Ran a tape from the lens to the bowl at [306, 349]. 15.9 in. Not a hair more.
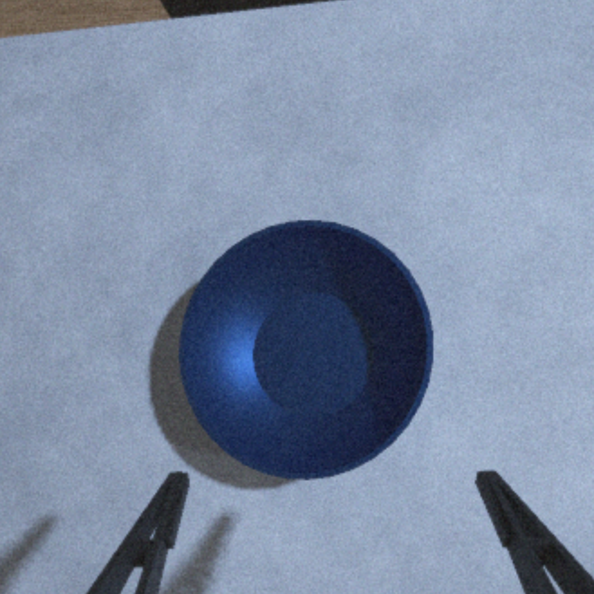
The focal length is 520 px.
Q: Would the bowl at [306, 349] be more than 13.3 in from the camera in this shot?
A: yes
